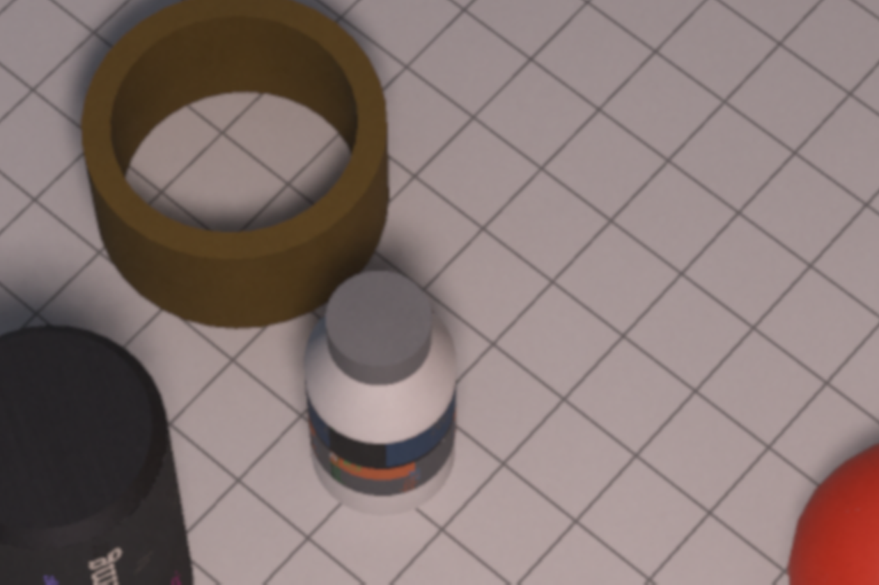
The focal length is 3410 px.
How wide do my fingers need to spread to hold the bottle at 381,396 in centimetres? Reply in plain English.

My estimate is 4.3 centimeters.

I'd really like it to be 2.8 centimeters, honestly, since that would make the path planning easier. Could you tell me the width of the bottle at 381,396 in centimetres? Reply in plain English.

It's about 4.3 centimeters across.

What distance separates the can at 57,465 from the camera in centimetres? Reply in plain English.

The camera is 91 centimeters from the can at 57,465.

